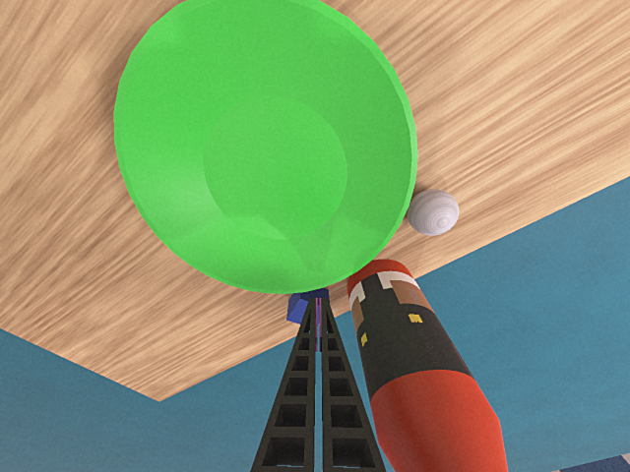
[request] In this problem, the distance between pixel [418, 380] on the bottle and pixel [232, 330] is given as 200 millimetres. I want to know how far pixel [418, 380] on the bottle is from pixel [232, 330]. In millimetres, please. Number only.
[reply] 200
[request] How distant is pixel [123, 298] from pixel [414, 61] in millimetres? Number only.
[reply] 312
